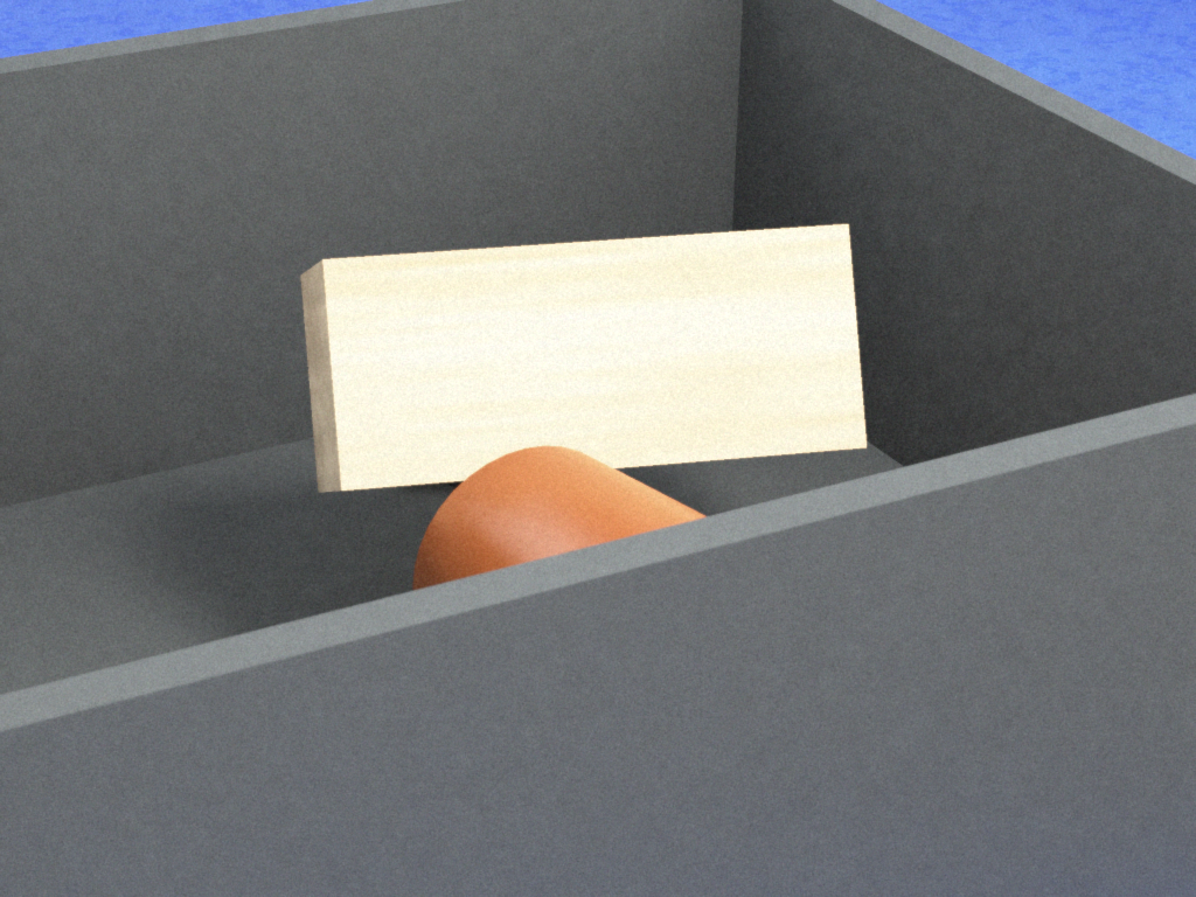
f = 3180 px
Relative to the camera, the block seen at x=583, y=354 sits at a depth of 0.72 meters.
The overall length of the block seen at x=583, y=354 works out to 0.128 meters.
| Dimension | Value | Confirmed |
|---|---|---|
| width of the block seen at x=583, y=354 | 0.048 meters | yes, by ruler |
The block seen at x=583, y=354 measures 0.048 meters across.
